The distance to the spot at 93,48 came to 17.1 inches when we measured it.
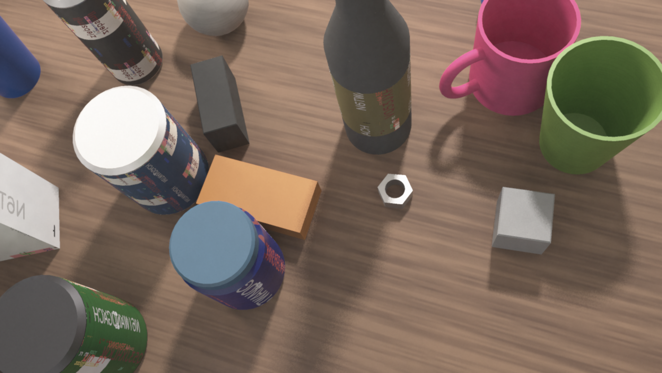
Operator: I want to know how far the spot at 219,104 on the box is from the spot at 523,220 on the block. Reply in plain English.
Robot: I get 8.6 inches.
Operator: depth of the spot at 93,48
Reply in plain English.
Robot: The answer is 17.1 inches.
